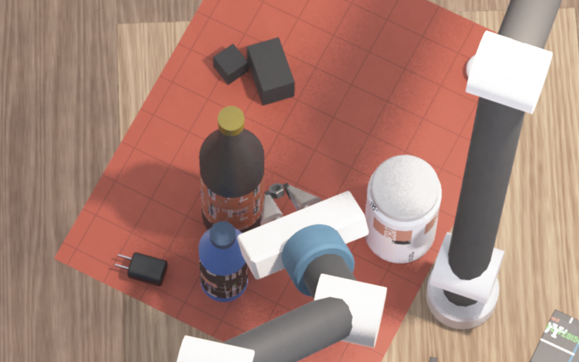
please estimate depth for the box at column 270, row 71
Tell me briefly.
About 12 feet.
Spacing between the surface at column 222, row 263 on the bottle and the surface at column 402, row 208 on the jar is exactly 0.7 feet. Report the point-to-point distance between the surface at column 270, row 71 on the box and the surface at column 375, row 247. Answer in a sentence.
It comes to 0.8 feet.
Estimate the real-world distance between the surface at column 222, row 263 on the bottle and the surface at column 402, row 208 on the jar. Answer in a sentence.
It comes to 0.7 feet.
